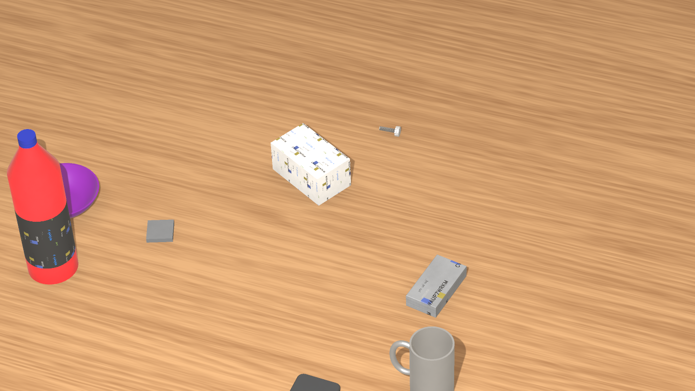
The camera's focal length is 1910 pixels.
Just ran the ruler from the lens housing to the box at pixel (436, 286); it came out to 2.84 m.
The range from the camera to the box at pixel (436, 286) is 2.84 m.
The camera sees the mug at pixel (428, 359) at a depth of 2.64 m.
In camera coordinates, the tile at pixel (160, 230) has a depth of 2.96 m.
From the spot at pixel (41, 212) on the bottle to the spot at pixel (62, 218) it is 0.04 m.
